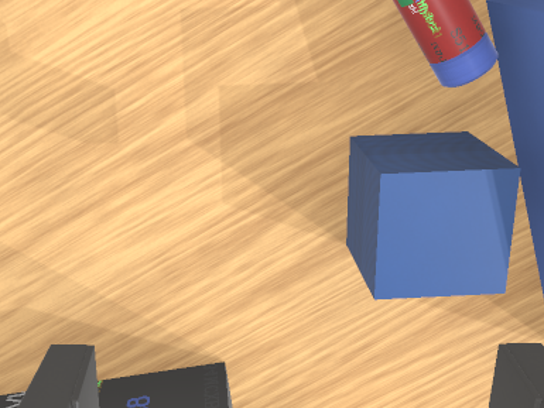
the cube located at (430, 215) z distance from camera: 7 in
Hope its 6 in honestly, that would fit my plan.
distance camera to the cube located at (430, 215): 7 in
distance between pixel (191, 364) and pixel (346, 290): 2 in
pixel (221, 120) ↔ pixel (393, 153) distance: 2 in
